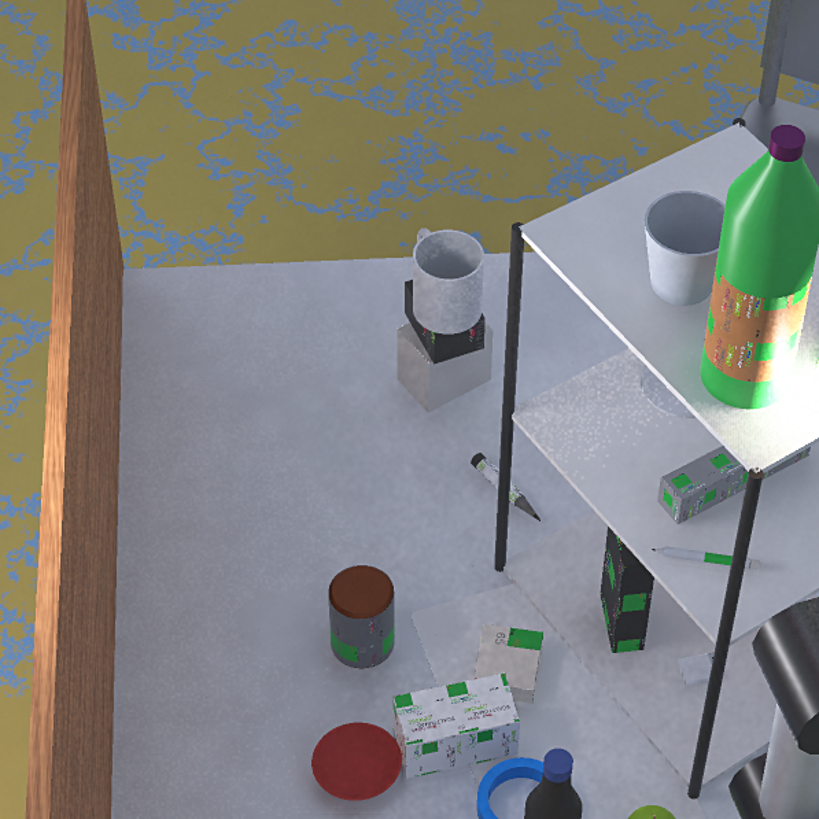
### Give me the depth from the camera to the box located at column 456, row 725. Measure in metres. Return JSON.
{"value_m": 2.4}

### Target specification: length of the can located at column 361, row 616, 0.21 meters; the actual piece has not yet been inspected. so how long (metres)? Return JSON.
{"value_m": 0.12}

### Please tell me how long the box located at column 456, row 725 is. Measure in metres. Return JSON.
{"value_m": 0.14}

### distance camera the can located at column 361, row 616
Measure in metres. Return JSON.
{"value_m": 2.44}

